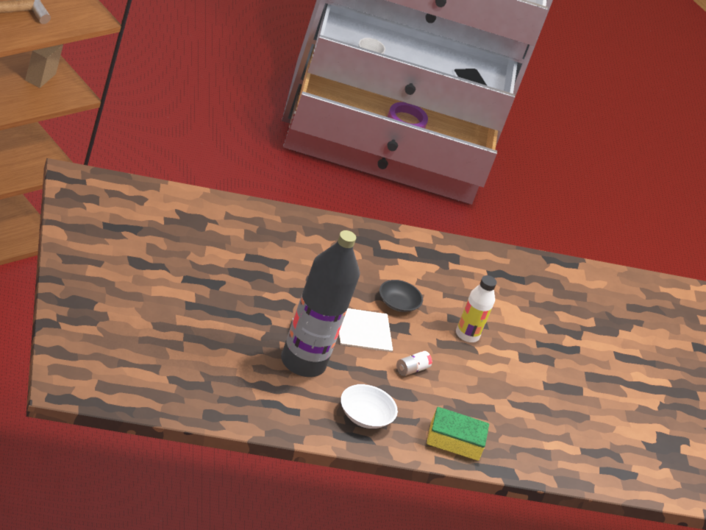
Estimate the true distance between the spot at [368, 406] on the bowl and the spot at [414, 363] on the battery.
0.14 m
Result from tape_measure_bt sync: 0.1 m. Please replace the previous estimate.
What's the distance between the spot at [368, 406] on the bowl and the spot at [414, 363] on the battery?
0.1 m
